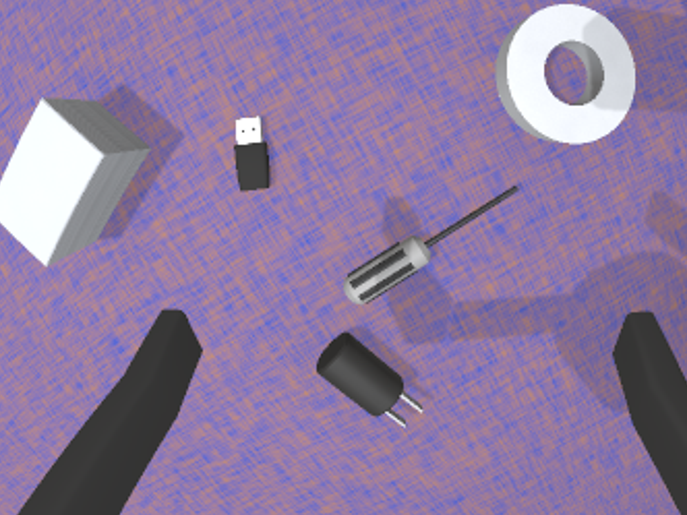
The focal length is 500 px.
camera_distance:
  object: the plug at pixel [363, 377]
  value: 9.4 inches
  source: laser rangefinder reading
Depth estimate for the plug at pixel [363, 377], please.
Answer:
9.4 inches
